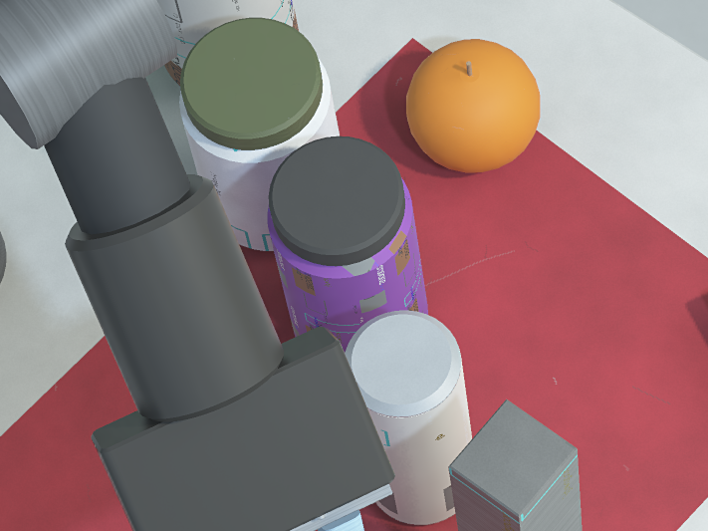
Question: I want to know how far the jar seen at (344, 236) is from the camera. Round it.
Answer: Around 1.35 m.

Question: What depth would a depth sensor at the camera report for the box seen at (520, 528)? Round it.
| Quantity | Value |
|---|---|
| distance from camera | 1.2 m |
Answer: 1.2 m.

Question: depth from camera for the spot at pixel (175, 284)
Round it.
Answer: Around 1.05 m.

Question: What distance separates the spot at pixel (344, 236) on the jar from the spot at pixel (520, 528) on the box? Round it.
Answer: Around 0.18 m.

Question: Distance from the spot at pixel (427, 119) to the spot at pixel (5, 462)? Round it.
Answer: Around 0.26 m.

